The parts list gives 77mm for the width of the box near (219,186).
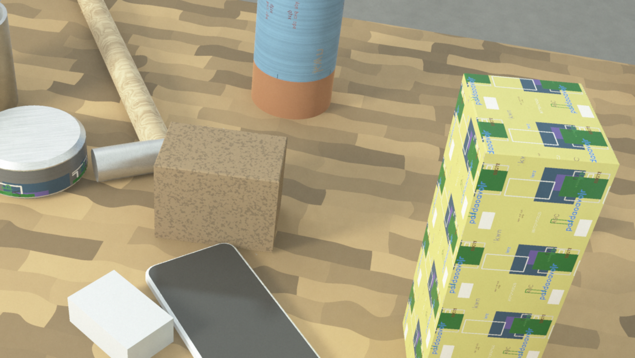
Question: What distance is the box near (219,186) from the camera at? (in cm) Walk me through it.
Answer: Real size = 7.7 cm (given)
Edges: (154, 178), (281, 195)
Size in the image = √((281 - 154)² + (195 - 178)²) = 128 px
Focal length ≈ 850 px
Distance from the camera = focal length · real size / size in the image = 850 · 7.7 / 128 = 51.1 cm
